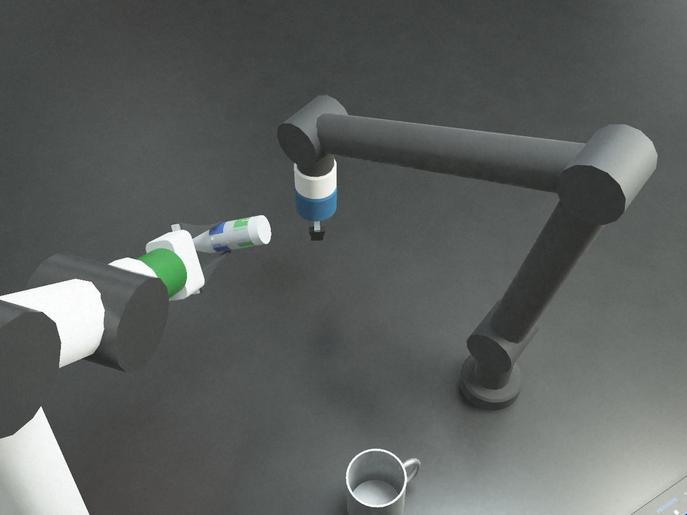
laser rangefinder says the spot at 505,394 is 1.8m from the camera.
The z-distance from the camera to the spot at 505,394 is 1.8m.
